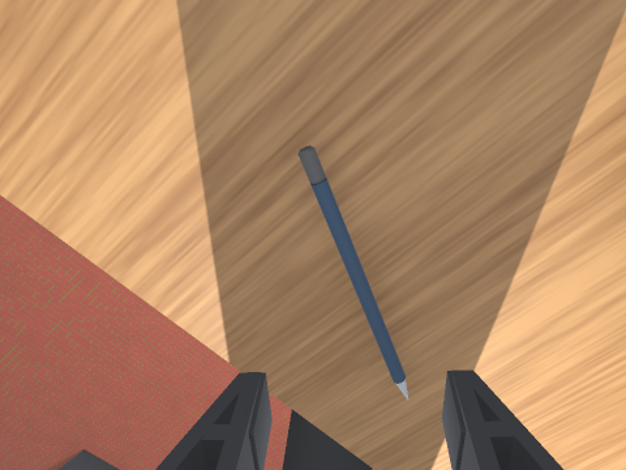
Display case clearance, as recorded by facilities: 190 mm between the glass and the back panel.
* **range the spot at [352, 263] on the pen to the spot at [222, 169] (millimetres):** 68
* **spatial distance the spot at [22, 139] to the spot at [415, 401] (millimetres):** 222
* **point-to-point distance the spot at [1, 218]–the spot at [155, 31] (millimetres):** 1086
